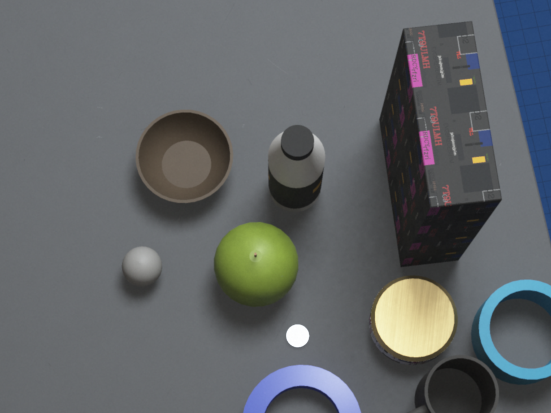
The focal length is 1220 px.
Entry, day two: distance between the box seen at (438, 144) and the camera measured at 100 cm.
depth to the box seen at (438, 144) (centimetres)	100
